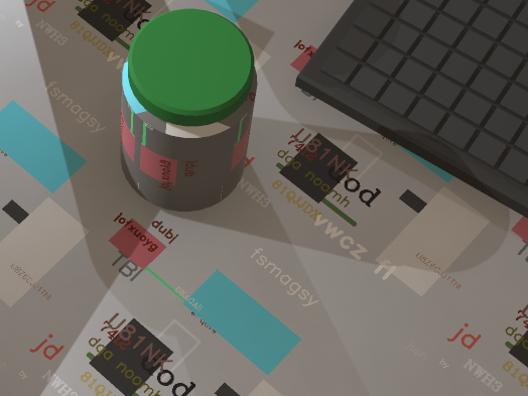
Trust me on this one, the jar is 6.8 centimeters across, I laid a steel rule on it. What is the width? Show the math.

Physical size = 6.8 cm (as stated)
There's nothing to calculate: the width is 6.8 cm.
